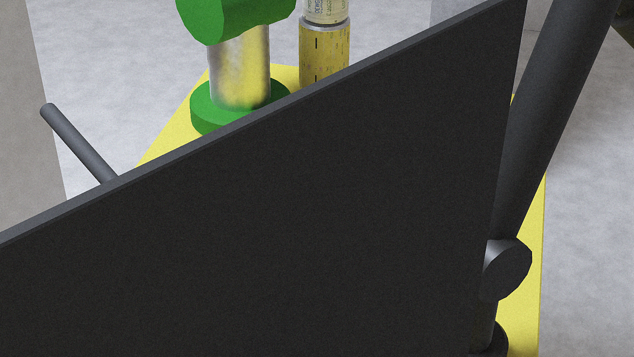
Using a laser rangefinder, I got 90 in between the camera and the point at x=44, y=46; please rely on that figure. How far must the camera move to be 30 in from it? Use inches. 60 in
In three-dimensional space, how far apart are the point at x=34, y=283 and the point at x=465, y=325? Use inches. Approximately 11.6 in
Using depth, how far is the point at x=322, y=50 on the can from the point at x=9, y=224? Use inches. Approximately 19 in
